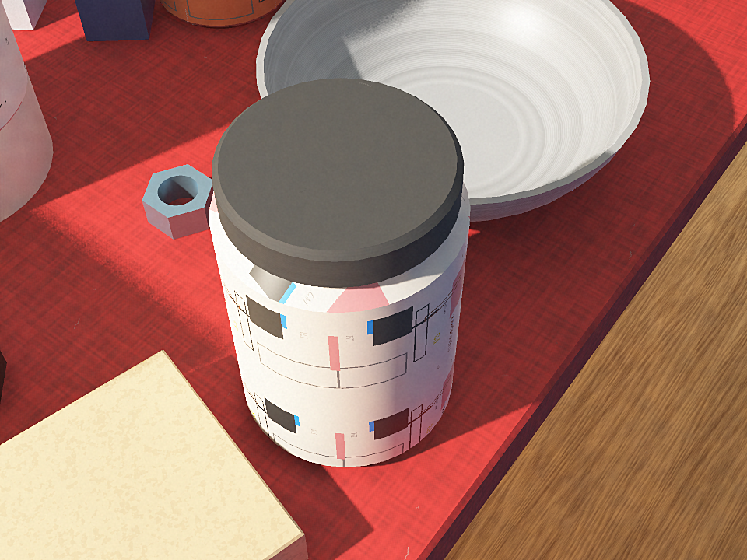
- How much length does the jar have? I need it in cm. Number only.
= 12.8
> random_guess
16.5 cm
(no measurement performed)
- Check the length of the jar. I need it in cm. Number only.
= 12.8
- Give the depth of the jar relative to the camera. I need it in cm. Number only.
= 25.2
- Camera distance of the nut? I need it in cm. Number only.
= 41.1
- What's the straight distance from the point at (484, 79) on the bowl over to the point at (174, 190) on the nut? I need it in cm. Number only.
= 14.9
